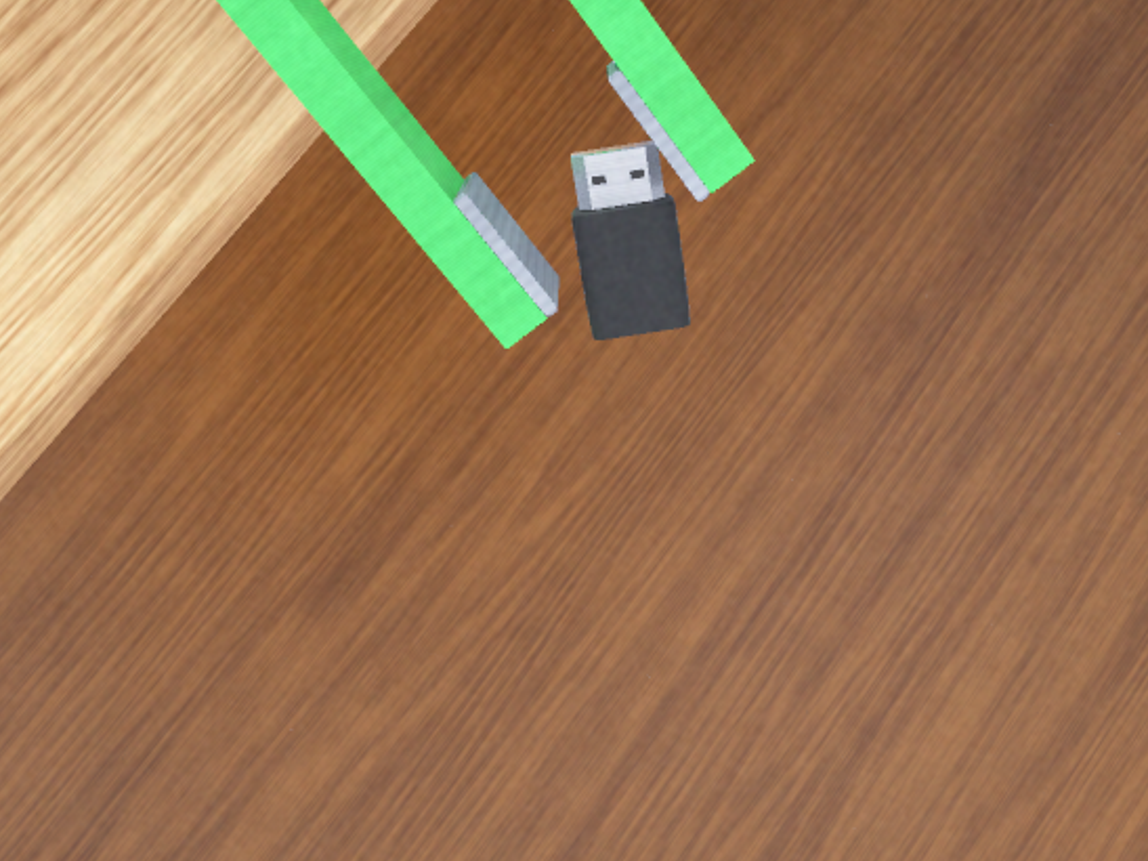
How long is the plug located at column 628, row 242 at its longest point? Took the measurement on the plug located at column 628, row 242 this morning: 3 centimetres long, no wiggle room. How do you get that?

True span ≈ 3.0 cm (given)
There's nothing to calculate: the length is 3.0 cm.
